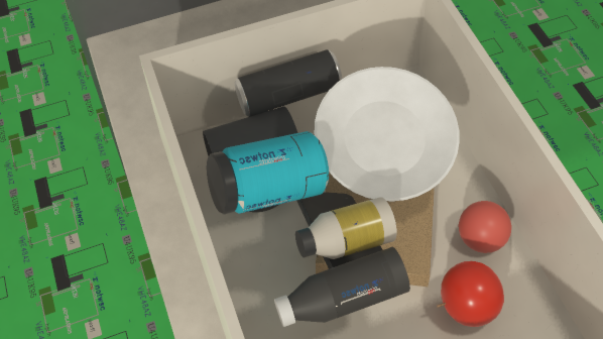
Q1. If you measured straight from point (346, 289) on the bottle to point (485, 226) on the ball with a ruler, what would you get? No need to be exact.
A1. About 23 cm

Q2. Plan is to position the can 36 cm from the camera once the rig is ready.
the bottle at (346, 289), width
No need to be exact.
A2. About 5 cm

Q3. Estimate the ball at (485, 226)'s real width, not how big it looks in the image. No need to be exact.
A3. About 6 cm

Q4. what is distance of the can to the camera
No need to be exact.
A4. About 108 cm

